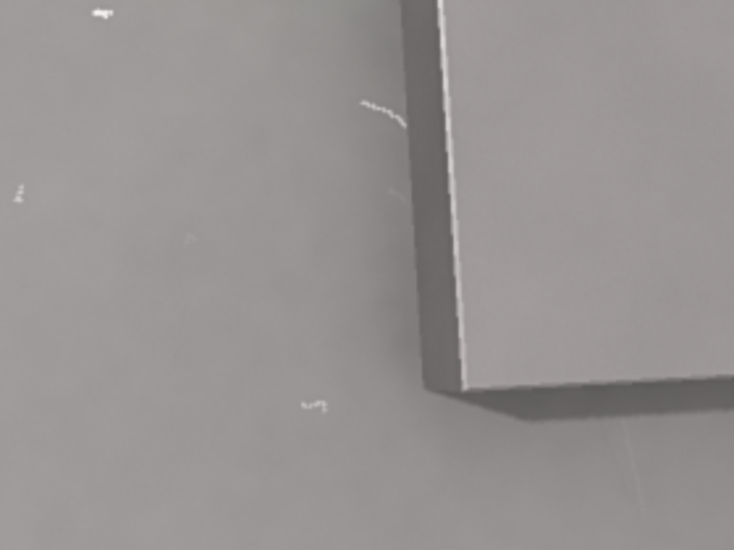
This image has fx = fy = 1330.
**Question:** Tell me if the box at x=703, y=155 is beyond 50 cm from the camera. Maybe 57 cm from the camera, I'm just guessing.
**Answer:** no

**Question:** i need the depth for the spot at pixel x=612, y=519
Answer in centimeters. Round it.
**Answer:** 33 cm

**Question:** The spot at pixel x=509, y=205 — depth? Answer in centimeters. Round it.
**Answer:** 30 cm

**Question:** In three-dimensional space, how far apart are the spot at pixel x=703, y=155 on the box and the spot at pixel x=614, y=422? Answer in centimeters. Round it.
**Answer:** 7 cm

